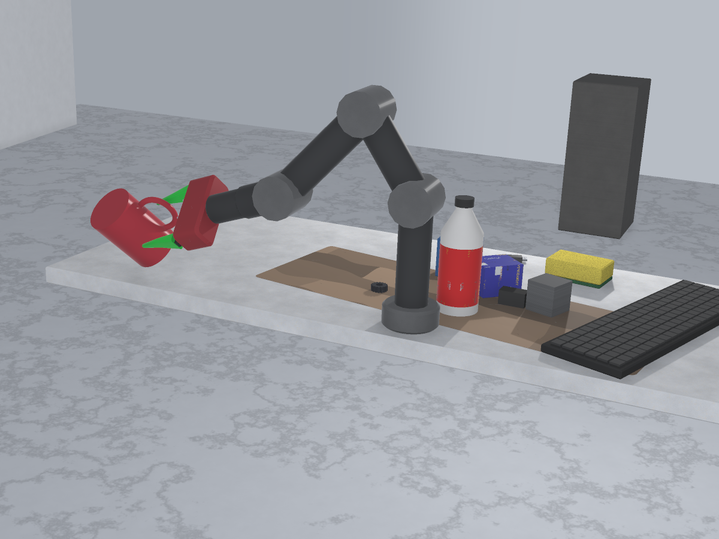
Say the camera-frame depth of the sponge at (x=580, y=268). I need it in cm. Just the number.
177

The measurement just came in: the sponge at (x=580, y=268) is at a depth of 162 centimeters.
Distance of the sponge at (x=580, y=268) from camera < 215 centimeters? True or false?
true

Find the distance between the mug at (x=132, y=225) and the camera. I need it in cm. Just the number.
151

